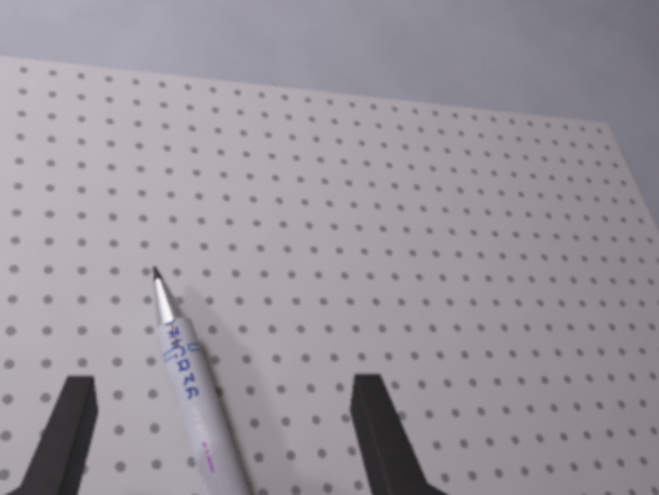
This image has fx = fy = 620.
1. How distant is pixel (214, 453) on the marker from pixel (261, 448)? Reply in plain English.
Pixel (214, 453) on the marker and pixel (261, 448) are 23 mm apart.
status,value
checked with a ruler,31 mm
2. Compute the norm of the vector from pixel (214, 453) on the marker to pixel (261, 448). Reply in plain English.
The Euclidean distance from pixel (214, 453) on the marker to pixel (261, 448) measures 31 mm.
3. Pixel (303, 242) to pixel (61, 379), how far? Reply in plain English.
Taking depth into account, pixel (303, 242) and pixel (61, 379) are 141 mm apart.
